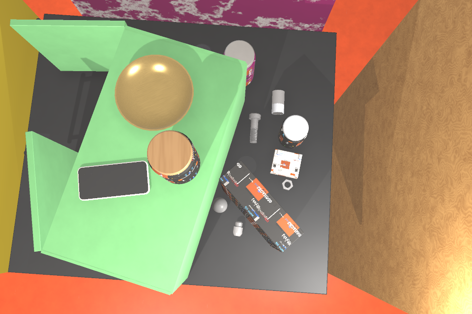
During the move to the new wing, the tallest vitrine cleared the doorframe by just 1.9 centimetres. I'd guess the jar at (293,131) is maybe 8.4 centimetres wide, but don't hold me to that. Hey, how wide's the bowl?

about 15.9 centimetres

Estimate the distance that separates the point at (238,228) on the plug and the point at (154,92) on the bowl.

about 43 centimetres

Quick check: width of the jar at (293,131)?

about 6.5 centimetres

